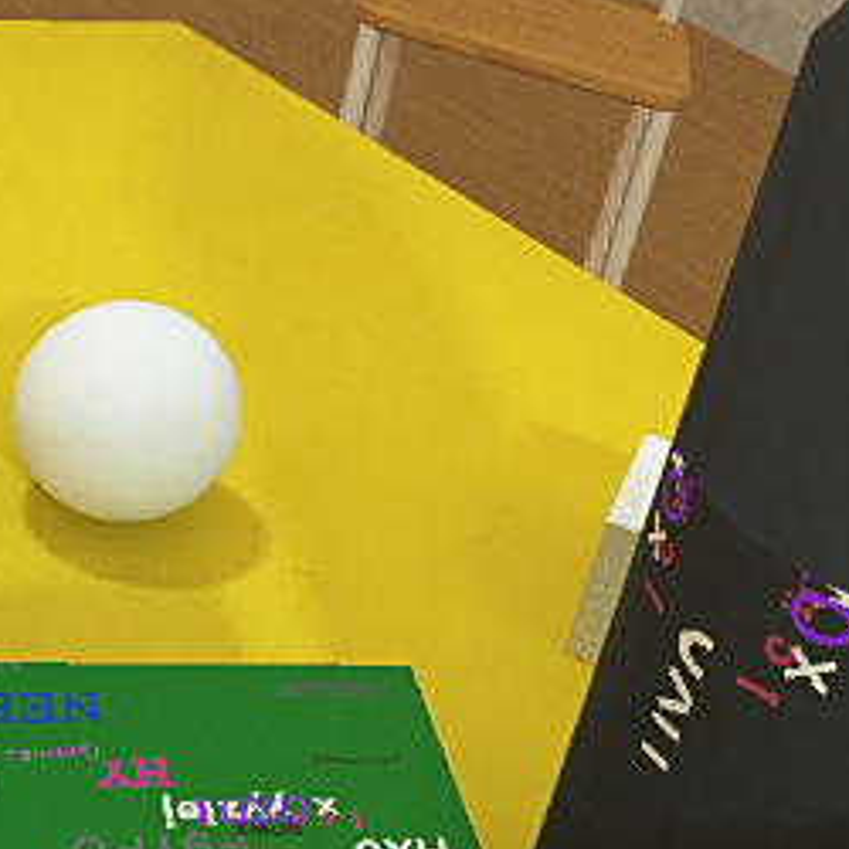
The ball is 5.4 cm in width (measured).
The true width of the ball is 5.4 cm.
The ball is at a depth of 39.8 cm.
